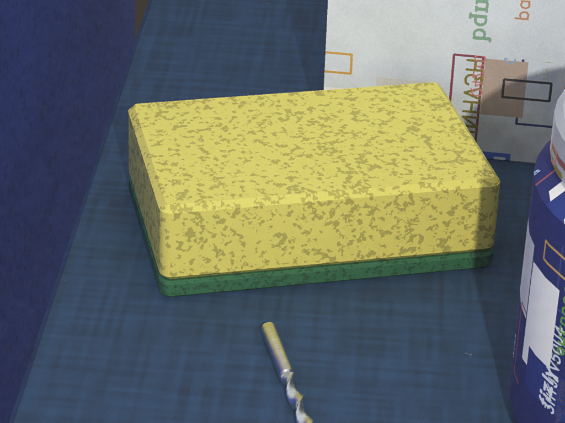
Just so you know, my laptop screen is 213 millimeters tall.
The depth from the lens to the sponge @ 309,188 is 590 millimeters.
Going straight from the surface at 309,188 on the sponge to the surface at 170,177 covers 43 millimeters.
